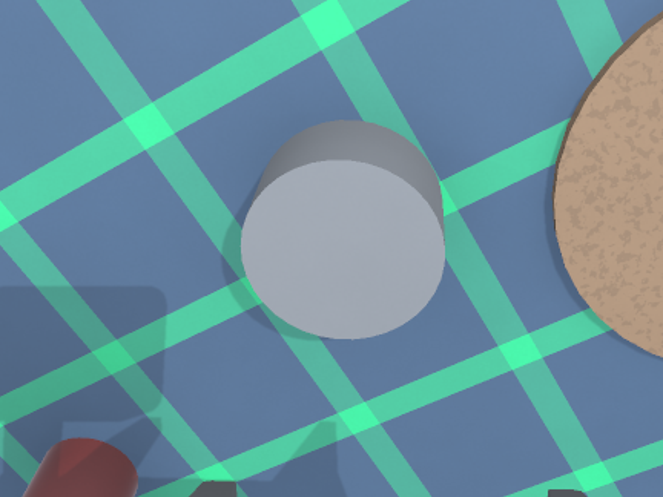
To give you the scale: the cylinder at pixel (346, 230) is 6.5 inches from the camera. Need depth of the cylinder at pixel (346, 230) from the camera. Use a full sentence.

The z-distance from the camera to the cylinder at pixel (346, 230) is 6.5 inches.

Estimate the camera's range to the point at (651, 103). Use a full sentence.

The point at (651, 103) has a depth from the camera of 6.5 inches.

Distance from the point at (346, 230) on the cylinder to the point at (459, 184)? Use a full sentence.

Going straight from the point at (346, 230) on the cylinder to the point at (459, 184) covers 1.2 inches.

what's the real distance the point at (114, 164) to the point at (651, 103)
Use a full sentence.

Measured in 3D, the distance from the point at (114, 164) to the point at (651, 103) is 4.4 inches.

